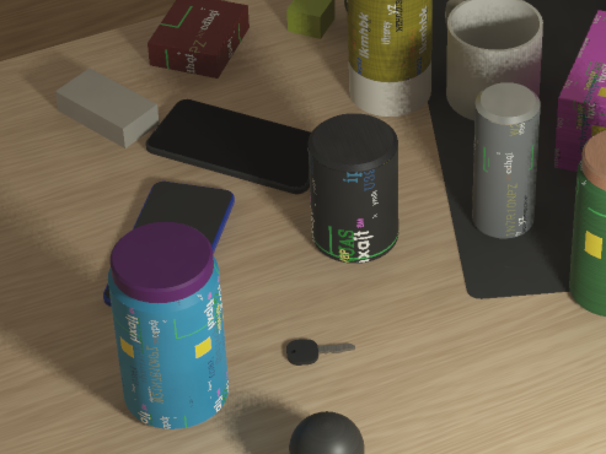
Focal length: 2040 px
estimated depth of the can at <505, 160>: 1.67 m
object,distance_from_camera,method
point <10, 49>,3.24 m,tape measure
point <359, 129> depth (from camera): 1.68 m
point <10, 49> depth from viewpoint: 3.24 m
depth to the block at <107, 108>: 1.85 m
